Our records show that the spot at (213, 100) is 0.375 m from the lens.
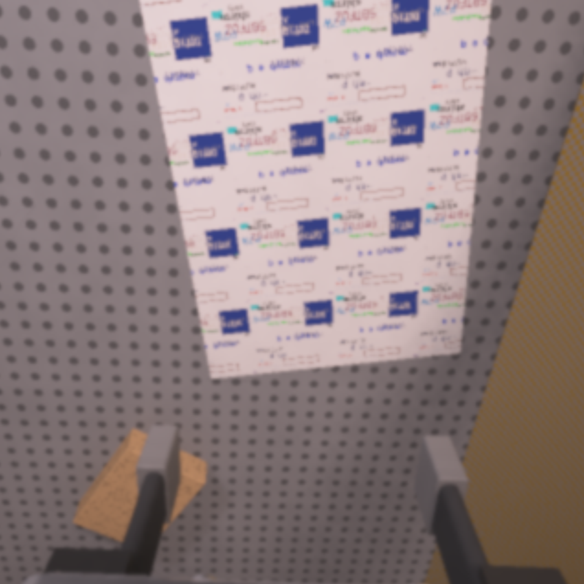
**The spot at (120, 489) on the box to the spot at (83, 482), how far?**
0.053 m

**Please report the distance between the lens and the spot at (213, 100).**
0.375 m

